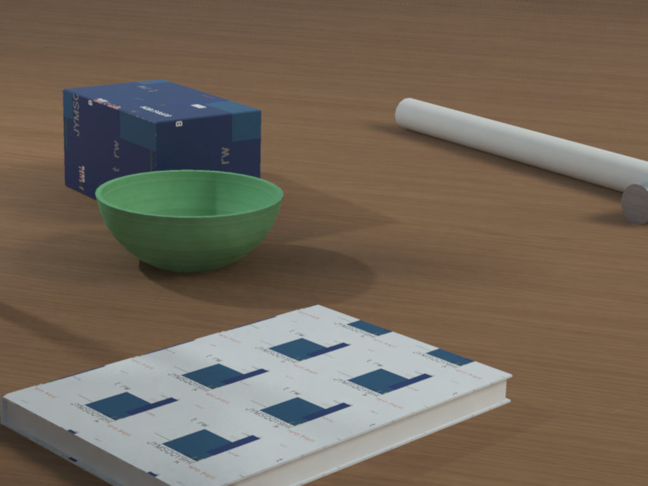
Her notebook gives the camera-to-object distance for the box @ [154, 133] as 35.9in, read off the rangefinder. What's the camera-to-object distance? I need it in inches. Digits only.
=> 35.9
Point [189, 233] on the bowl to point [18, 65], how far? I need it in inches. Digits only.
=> 27.8
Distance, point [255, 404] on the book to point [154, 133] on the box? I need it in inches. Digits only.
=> 12.6
